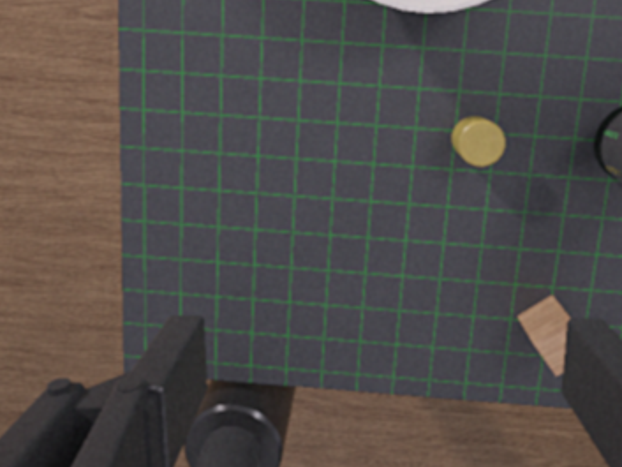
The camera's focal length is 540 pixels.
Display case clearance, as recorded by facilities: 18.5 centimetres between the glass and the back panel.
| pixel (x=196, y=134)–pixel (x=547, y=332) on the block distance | 32.5 centimetres |
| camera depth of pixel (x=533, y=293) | 47 centimetres |
